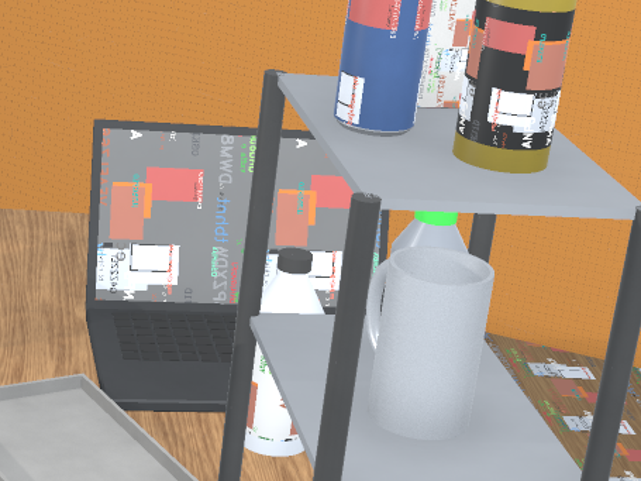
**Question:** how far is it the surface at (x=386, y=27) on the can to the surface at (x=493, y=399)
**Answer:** 283 millimeters.

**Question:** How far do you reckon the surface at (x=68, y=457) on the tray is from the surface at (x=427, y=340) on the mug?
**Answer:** 454 millimeters.

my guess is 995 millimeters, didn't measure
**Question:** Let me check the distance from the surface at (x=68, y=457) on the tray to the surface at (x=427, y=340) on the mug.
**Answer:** 454 millimeters.

